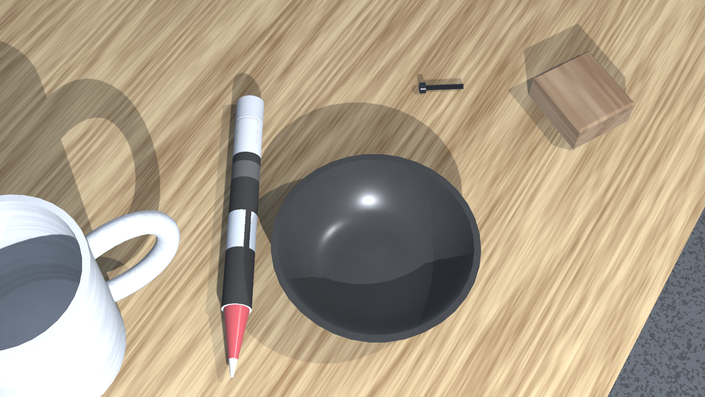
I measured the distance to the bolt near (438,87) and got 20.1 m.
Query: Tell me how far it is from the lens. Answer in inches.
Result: Roughly 20.1 inches. The 20.1 m figure must have the wrong number or unit.
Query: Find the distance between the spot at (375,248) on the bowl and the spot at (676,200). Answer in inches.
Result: 5.9 inches.
